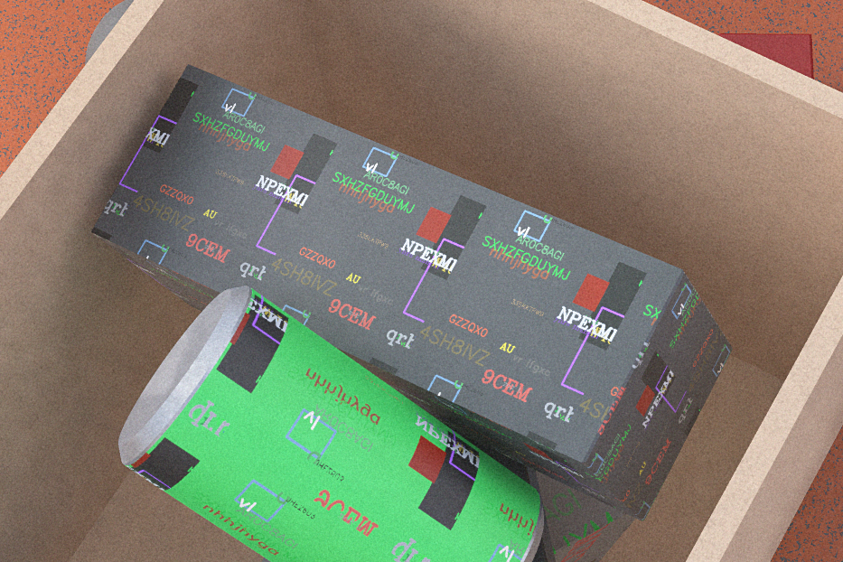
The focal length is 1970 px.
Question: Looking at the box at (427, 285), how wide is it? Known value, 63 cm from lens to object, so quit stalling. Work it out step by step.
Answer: Depth = 63.0 cm (from the question)
Edges: (372, 372), (464, 179)
Apparent span = sqrt((464 - 372)**2 + (372 - 179)**2) = 214 px
True span = depth * apparent span / focal length = 63.0 * 214 / 1970 = 6.8 cm
